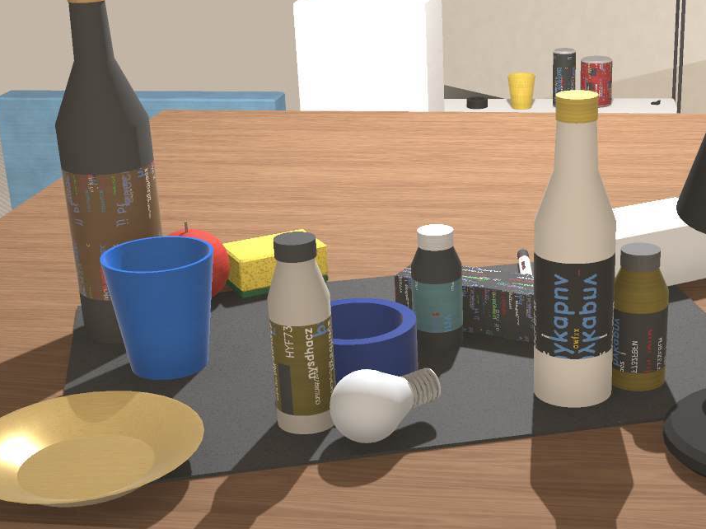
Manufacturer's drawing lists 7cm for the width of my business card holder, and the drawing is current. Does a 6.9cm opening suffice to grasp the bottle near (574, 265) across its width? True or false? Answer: True.
